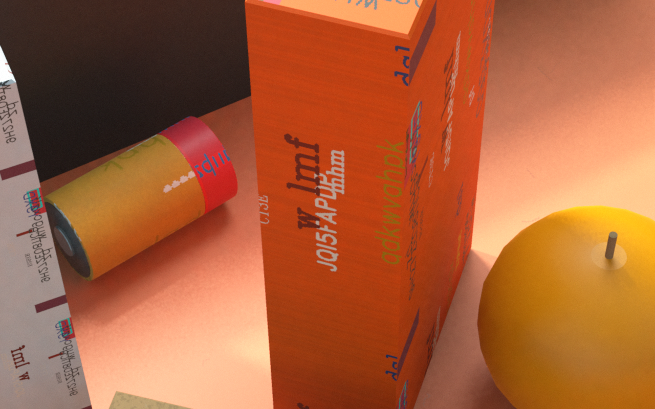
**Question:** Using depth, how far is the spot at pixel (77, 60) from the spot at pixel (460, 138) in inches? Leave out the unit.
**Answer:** 6

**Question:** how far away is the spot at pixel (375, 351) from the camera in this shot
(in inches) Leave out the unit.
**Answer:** 18.1

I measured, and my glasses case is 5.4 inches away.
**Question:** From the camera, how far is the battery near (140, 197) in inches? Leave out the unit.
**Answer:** 21.2

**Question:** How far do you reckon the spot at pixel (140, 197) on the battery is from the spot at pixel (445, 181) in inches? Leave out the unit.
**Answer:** 4.9

